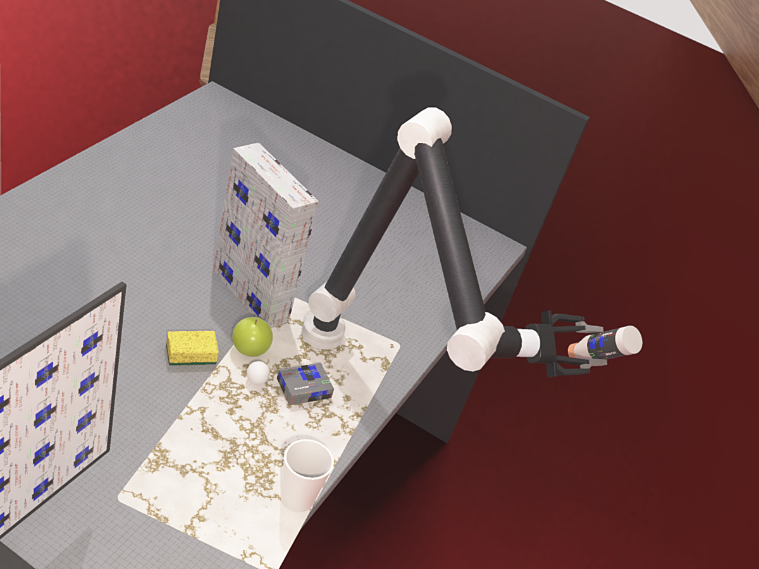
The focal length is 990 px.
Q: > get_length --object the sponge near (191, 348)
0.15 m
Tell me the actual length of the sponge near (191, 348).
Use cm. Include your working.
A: Real size ≈ 15.0 cm (as stated)
So the length is 15.0 cm.
